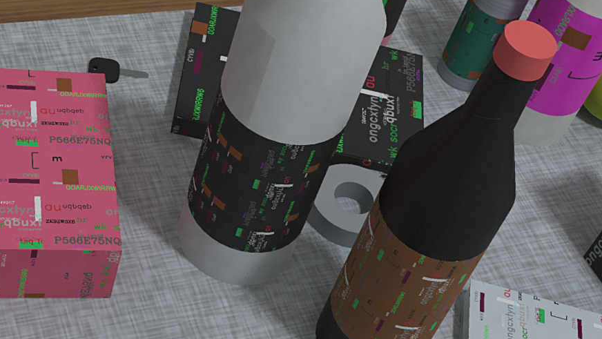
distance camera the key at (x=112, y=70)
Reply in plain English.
Measured from the camera, the key at (x=112, y=70) is 96.5 cm away.
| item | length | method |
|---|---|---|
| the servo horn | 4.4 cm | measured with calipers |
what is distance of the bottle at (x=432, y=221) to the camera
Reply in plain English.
The camera sees the bottle at (x=432, y=221) at a depth of 70.3 cm.
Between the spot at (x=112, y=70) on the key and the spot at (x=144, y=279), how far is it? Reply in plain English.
The direct distance between the spot at (x=112, y=70) on the key and the spot at (x=144, y=279) works out to 20.6 cm.
